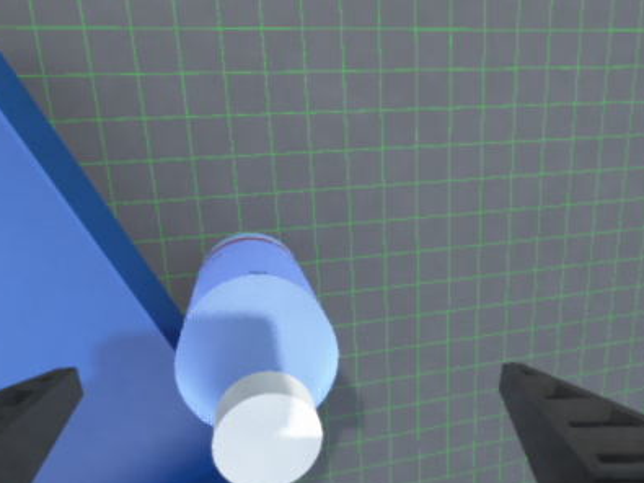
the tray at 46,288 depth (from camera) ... 26 cm
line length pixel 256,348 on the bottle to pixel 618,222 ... 30 cm
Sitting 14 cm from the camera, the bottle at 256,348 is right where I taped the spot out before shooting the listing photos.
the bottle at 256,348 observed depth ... 14 cm
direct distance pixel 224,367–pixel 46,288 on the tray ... 16 cm
